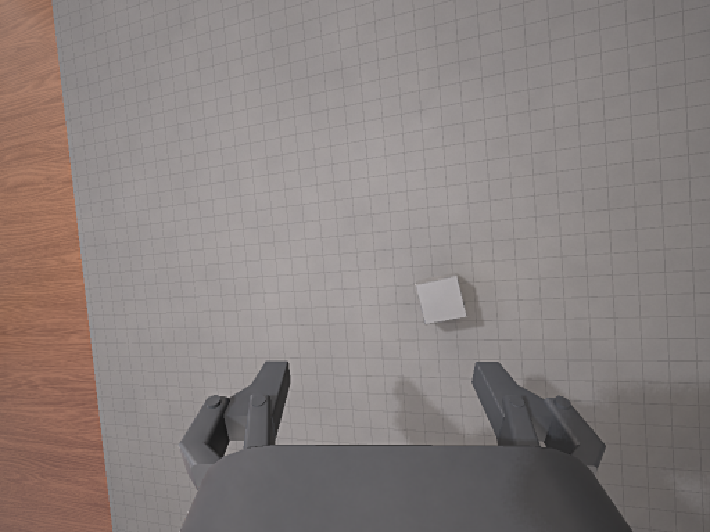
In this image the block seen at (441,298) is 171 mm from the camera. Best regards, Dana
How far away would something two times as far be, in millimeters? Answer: 342 mm
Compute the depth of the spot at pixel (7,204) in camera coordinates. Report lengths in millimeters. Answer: approx. 1476 mm
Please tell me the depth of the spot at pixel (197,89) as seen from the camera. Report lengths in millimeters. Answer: approx. 229 mm
